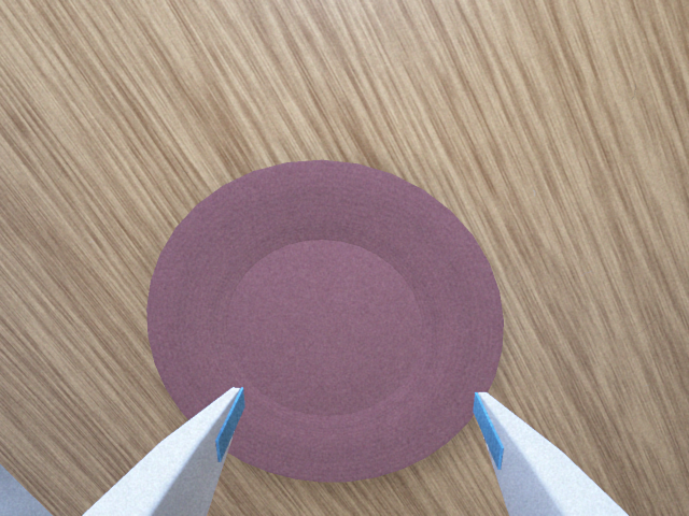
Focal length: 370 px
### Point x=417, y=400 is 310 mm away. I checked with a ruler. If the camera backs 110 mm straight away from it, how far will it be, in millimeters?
420 mm

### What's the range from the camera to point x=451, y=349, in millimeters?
around 294 mm

